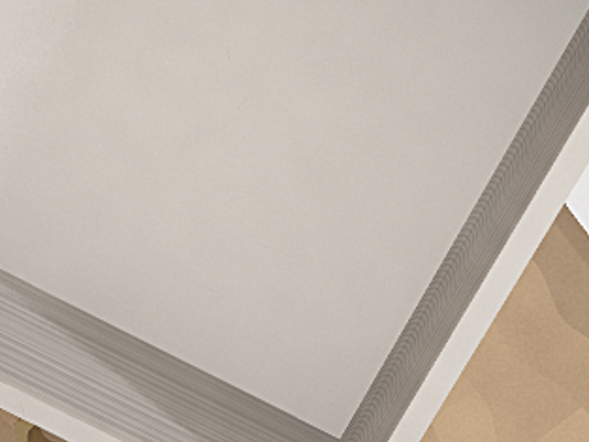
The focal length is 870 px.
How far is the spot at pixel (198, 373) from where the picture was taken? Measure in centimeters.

21.9 centimetres.

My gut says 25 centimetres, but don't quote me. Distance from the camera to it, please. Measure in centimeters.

21.9 centimetres.

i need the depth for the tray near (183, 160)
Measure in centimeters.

20.9 centimetres.

